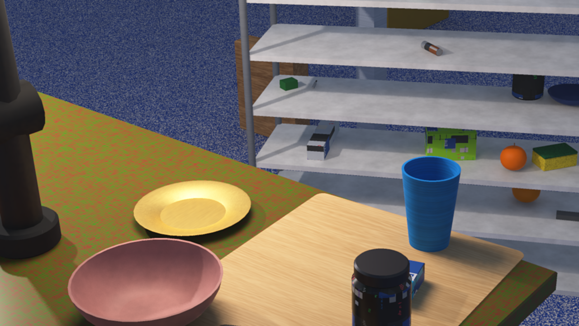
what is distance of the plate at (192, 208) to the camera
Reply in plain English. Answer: I'd say 1.333 m.
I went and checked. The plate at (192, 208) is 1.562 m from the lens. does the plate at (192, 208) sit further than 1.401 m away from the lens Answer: yep
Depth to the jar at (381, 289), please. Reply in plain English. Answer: 1.087 m.
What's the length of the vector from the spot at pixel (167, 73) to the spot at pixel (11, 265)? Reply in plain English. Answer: I get 3.075 m.
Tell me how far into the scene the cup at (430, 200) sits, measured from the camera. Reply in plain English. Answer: It's 1.366 m away.
